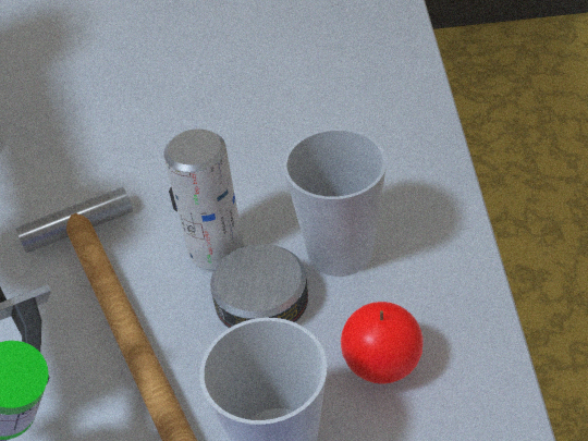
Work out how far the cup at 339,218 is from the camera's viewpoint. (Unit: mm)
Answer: 768mm
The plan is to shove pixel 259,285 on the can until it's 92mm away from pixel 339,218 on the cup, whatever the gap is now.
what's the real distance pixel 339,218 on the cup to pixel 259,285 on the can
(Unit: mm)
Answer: 93mm
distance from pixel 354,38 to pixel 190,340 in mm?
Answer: 459mm
